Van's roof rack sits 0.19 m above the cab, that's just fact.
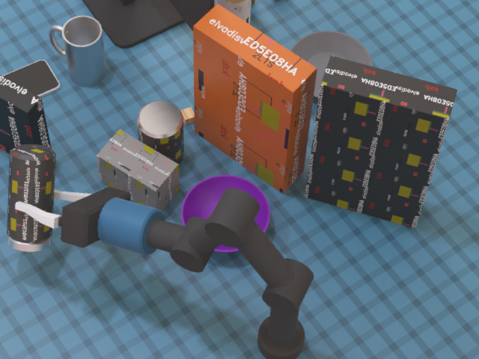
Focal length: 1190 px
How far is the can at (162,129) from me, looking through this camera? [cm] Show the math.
Actual span: about 7.2 cm
Edge pixels: (138, 132), (182, 132)
Span in pixels = 182 - 138 = 44 px
Depth = focal length * actual span / span in pixels = 1190 * 7.2 / 44 = 194.7 cm
